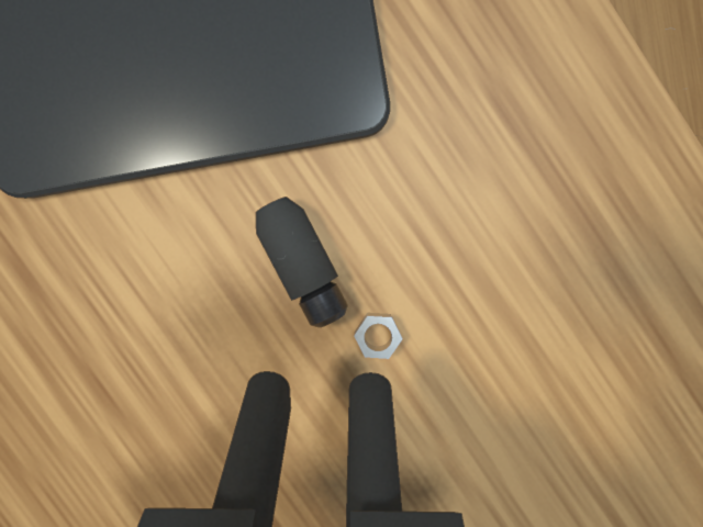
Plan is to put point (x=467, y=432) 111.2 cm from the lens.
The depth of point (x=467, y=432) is 20.9 cm.
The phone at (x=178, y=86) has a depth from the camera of 19.3 cm.
